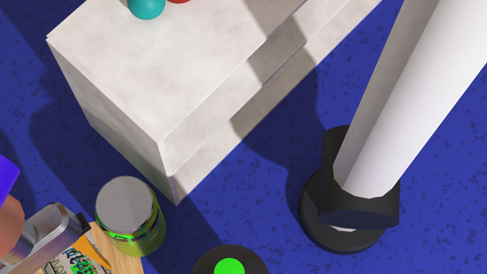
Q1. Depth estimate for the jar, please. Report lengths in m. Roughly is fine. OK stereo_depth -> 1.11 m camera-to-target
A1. 1.11 m

